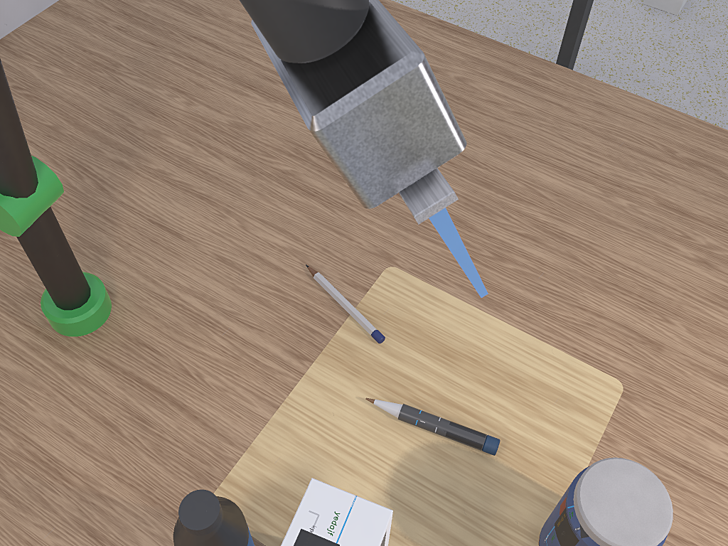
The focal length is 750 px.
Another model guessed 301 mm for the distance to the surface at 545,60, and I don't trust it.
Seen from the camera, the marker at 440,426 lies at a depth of 755 mm.
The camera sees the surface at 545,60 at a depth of 1128 mm.
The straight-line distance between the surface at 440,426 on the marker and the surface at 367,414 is 78 mm.
